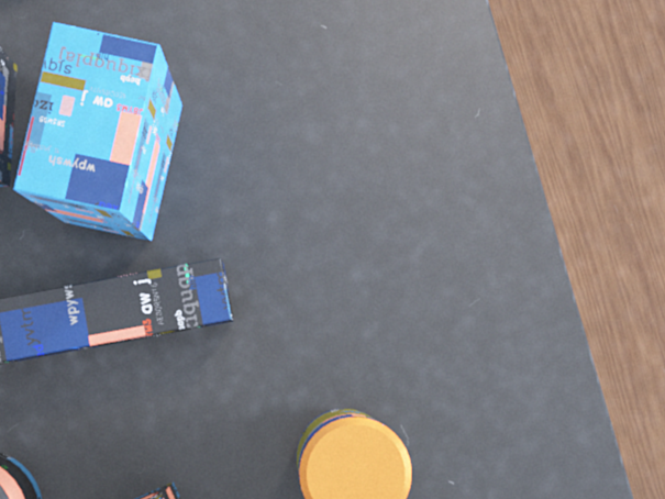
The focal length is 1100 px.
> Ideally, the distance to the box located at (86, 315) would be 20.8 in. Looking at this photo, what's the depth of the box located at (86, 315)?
28.7 in.
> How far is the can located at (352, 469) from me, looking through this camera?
25.4 in.
